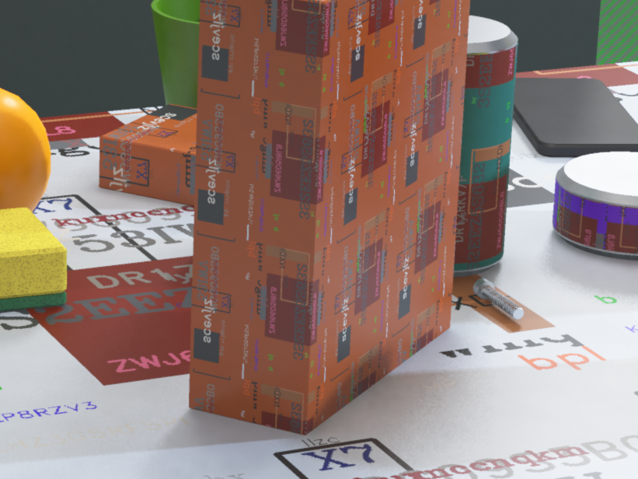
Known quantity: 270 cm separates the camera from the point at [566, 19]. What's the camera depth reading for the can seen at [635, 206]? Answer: 181.8 cm.
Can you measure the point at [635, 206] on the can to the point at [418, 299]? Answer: 23.9 cm.
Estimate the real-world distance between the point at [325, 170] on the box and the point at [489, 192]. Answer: 30.8 cm.
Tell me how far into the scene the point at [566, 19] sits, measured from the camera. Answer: 270 cm.
